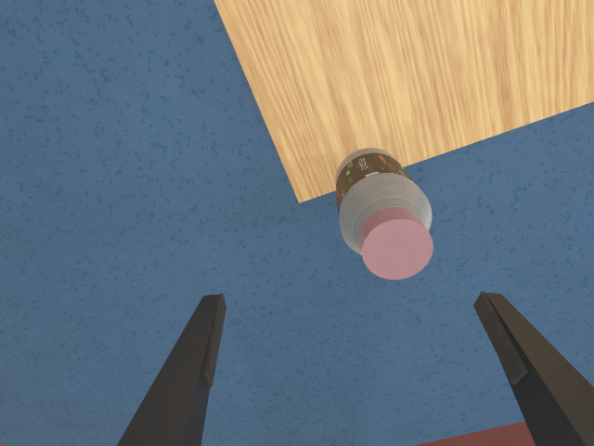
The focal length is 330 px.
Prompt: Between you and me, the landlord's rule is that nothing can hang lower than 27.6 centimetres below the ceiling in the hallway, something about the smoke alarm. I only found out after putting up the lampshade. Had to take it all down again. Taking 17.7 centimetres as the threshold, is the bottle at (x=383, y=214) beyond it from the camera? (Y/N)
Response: N

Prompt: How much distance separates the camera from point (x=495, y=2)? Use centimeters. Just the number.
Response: 18

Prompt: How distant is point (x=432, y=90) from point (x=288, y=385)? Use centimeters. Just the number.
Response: 28.4

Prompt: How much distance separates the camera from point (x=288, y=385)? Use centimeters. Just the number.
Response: 32.3

